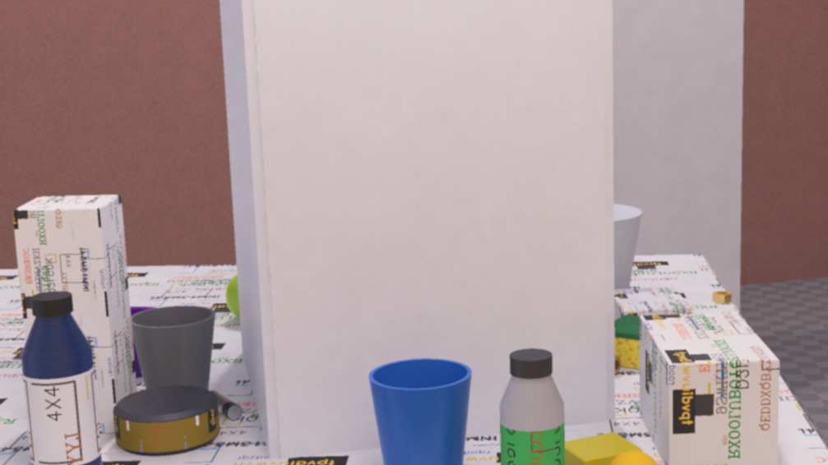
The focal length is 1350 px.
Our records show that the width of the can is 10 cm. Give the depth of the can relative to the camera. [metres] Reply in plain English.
1.316 m from the camera.

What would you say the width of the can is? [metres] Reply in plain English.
No need to estimate: it's 0.1 m.

